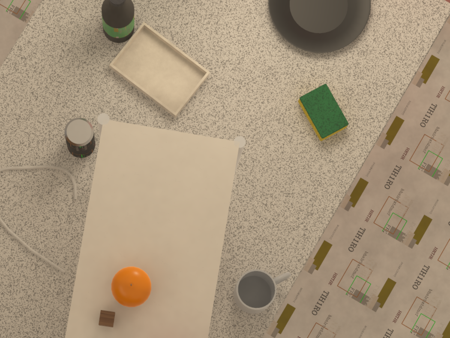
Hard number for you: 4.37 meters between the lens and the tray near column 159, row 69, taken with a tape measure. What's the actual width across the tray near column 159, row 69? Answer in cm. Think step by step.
Distance = 437.0 cm (your figure)
Edges: (142, 92), (176, 46)
Span in pixels = √((176 − 142)² + (92 − 46)²) = 57 px
Focal length ≈ 1720 px
True span = distance × span in pixels / focal length = 437.0 × 57 / 1720 = 14.5 cm
